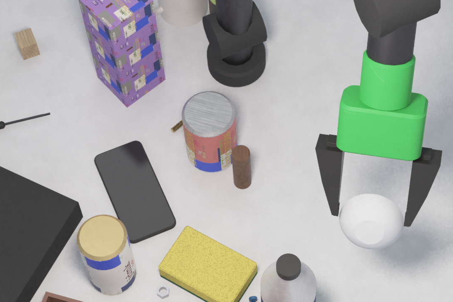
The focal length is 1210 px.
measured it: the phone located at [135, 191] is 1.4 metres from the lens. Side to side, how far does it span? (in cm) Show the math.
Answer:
Distance ≈ 140.0 cm (your figure)
Edge pixels: (111, 202), (158, 181)
Size in pixels = sqrt((158 - 111)^2 + (202 - 181)^2) = 51 px
Actual size = distance * size in pixels / focal length = 140.0 * 51 / 1210 = 5.9 cm
